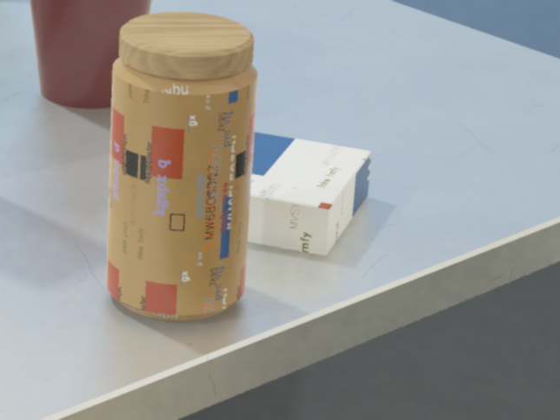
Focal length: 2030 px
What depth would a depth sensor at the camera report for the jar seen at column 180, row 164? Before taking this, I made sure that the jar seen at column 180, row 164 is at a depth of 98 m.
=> That 98 m doesn't fit this picture. I'd estimate 97.8 cm.
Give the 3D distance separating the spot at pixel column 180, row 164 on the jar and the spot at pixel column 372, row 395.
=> approx. 196.1 cm
